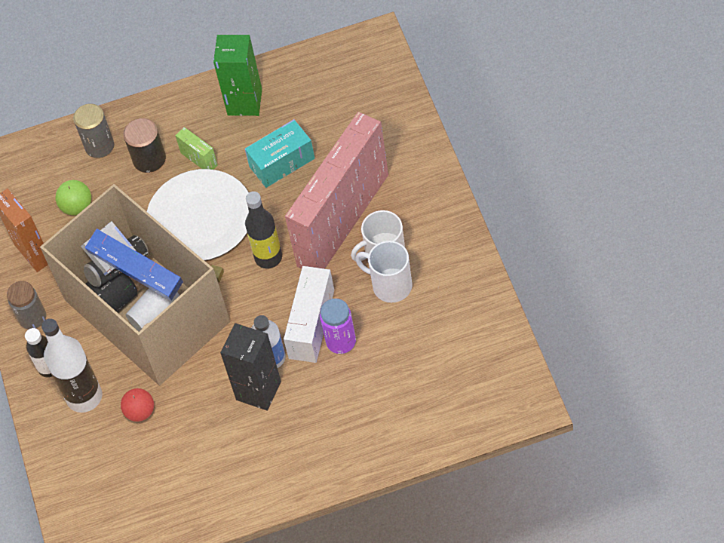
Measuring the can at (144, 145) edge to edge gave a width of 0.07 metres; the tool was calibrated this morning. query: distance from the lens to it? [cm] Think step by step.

Real span: about 7.0 cm (given)
Edges: (128, 151), (161, 139)
Span in the image = sqrt((161 - 128)^2 + (151 - 139)^2) = 35 px
Focal length: about 1850 px
Depth = focal length * real span / span in the image = 1850 * 7.0 / 35 = 370.0 cm
